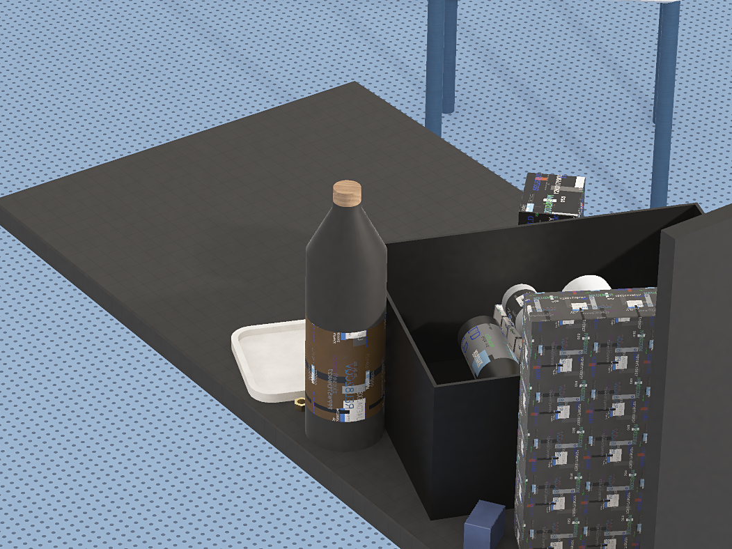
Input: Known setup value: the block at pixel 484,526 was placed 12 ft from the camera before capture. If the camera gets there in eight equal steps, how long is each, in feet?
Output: 1.5
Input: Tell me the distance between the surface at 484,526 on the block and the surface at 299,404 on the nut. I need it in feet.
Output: 1.1
